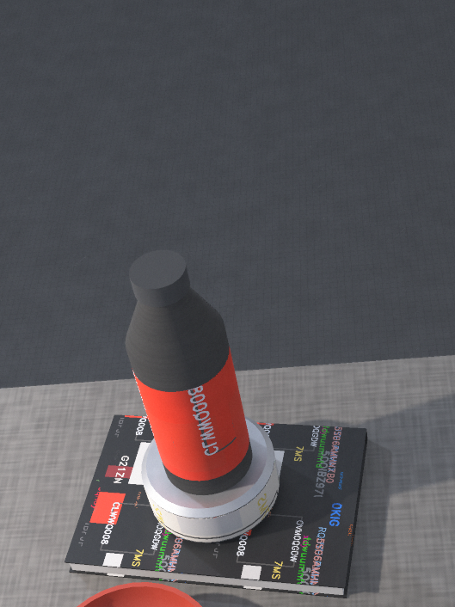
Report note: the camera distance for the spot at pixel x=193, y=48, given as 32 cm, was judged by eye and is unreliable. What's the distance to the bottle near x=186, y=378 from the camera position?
Approx. 57 cm
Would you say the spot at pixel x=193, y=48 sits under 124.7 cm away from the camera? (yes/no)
No
